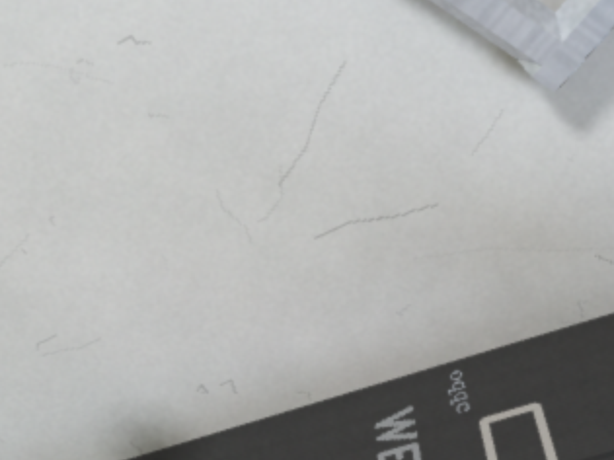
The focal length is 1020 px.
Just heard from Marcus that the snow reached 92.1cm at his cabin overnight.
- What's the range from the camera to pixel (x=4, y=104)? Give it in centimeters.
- 12.6cm
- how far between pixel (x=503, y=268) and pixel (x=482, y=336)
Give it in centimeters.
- 1.2cm
